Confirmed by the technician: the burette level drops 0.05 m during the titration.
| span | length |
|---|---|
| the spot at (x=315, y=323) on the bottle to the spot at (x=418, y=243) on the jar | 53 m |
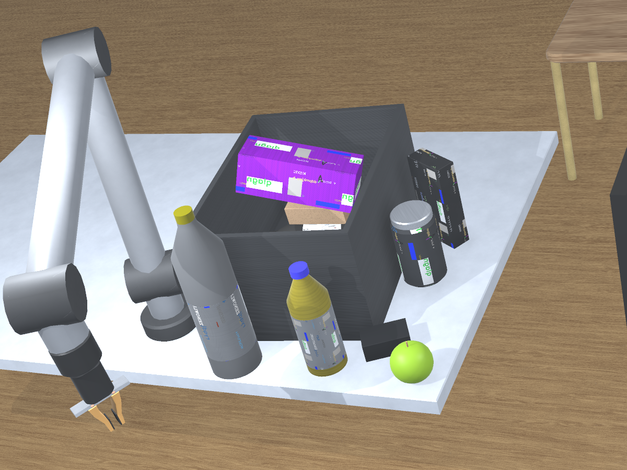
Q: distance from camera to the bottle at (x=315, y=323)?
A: approx. 1.9 m
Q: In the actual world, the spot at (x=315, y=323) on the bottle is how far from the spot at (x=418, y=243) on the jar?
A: That 53 m doesn't fit this picture. I'd estimate 0.25 m.
